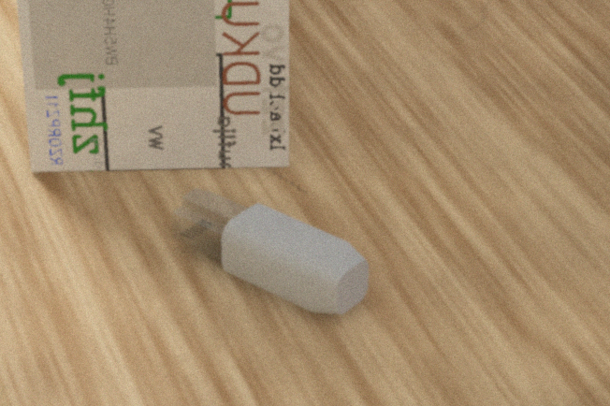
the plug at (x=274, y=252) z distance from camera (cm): 41
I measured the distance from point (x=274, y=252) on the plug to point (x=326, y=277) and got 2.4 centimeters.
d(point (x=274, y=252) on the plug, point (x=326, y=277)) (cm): 2.4
